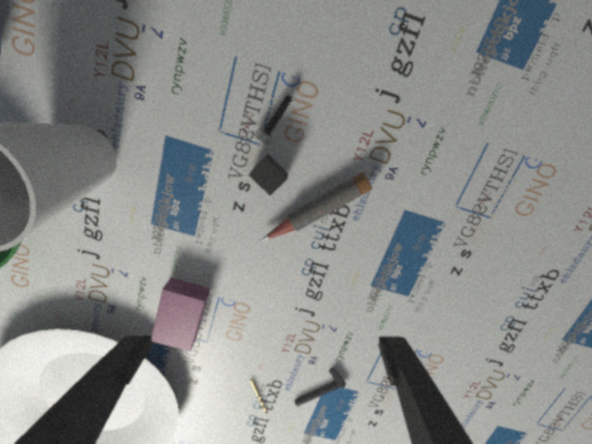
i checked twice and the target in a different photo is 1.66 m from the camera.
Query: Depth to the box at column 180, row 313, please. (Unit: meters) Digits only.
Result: 0.328
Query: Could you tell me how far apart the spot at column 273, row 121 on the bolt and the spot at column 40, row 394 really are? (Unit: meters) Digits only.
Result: 0.416
